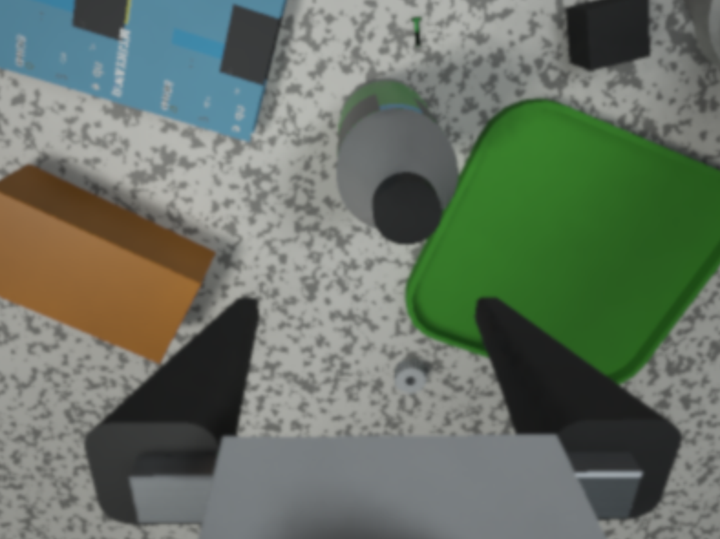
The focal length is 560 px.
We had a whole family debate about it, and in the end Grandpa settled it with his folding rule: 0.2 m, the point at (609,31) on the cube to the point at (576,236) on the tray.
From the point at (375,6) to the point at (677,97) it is 0.28 m.
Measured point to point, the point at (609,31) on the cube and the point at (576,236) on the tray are 0.2 m apart.
